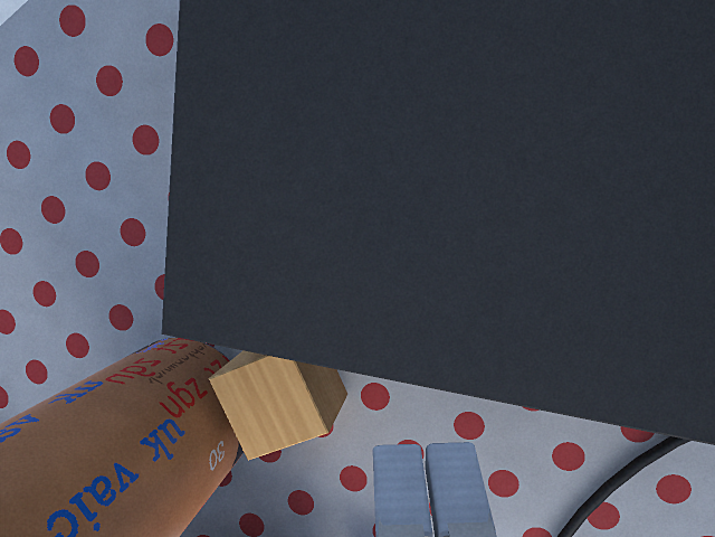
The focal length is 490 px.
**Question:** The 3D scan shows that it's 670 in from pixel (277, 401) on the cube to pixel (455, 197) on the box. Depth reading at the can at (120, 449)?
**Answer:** The depth is 5.6 in.

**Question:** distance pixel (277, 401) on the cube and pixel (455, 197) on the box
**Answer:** About 4.1 in, going by the photo. Is 670 in a typo?

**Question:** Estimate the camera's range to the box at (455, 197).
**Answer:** Around 4.5 in.

